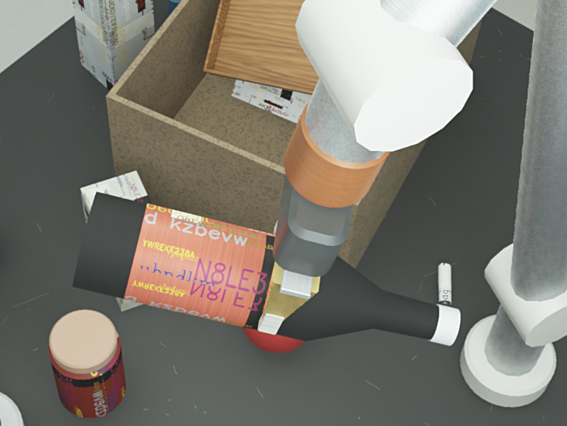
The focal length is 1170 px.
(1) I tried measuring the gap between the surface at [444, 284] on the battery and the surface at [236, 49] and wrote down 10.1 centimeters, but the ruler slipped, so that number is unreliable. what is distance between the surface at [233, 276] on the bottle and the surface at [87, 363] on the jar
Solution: 31.8 centimeters.
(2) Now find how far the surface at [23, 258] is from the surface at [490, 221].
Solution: 55.1 centimeters.
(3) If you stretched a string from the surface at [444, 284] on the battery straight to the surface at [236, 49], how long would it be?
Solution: 36.8 centimeters.
